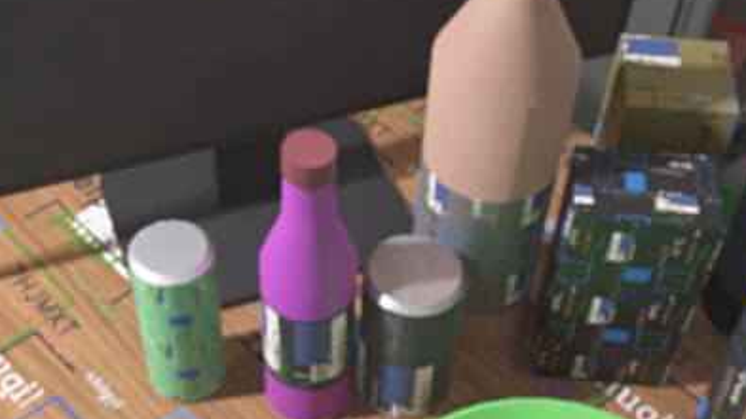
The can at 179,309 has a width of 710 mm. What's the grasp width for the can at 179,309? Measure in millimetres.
Roughly 52 mm. The 710 mm figure must have the wrong number or unit.
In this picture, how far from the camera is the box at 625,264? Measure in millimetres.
~746 mm.
